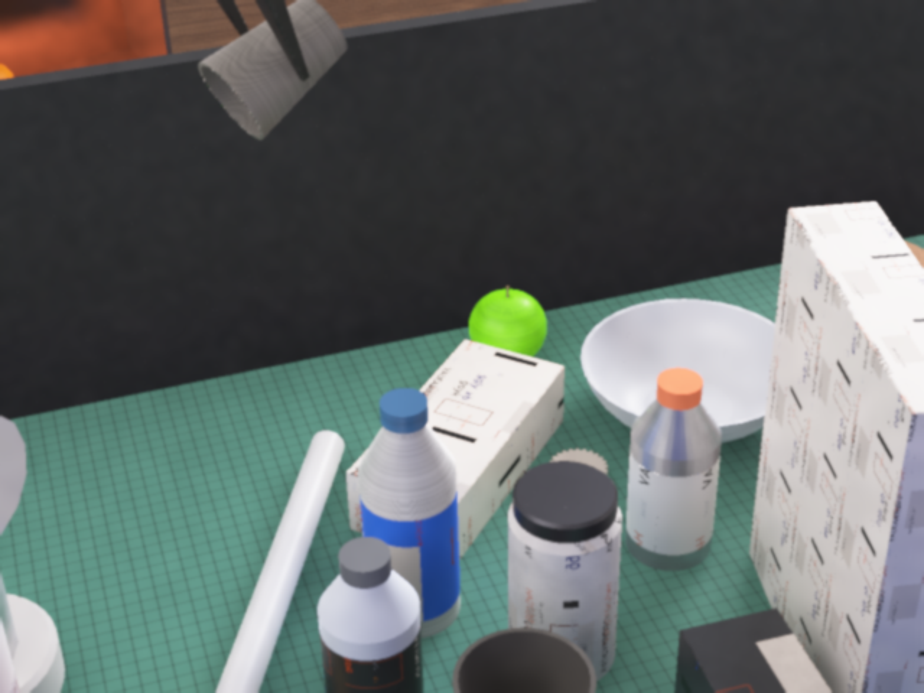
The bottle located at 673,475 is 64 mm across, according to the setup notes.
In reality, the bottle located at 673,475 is 64 mm wide.
